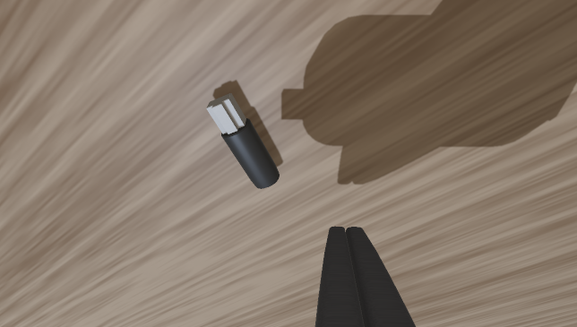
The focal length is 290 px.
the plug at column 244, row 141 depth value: 13.3 cm
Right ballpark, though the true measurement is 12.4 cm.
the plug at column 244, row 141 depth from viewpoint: 12.4 cm
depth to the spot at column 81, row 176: 15.3 cm
